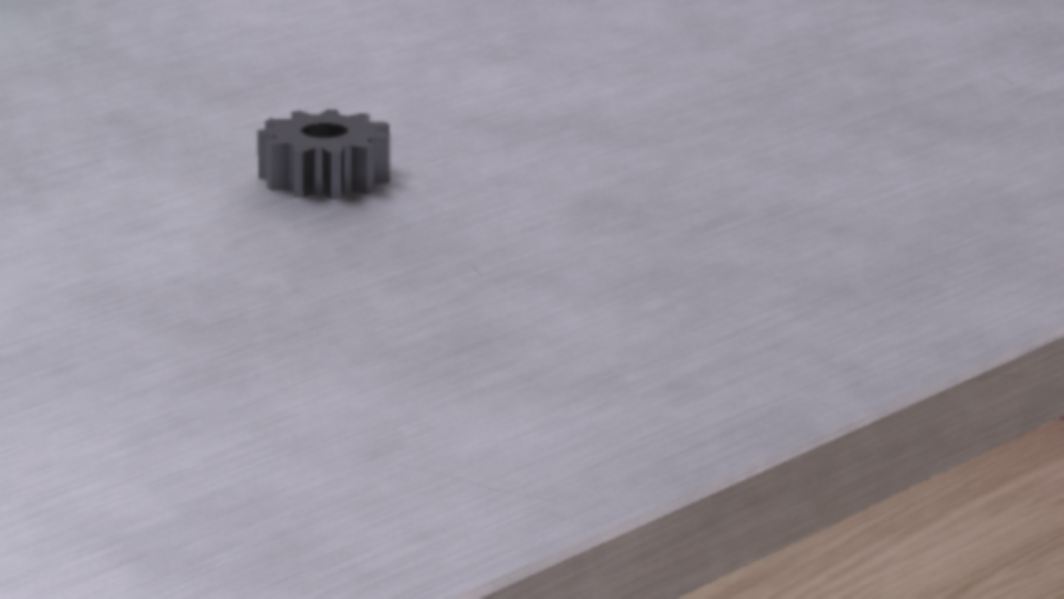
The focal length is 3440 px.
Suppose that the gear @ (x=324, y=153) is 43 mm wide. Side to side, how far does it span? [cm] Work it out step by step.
Actual size = 4.3 cm, as given
No estimate is needed, so the answer is 4.3 cm.
